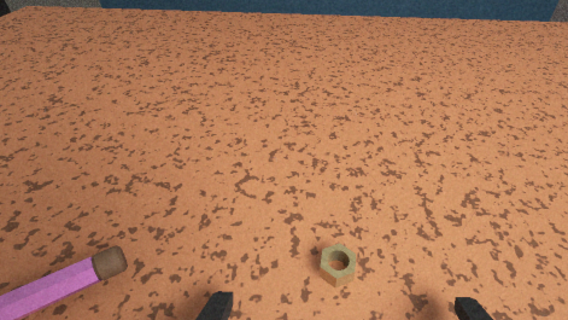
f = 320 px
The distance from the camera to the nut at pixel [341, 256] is 123 mm.
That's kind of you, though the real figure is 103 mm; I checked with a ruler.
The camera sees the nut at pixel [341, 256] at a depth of 103 mm.
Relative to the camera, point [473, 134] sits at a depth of 155 mm.
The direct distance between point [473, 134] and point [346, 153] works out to 71 mm.
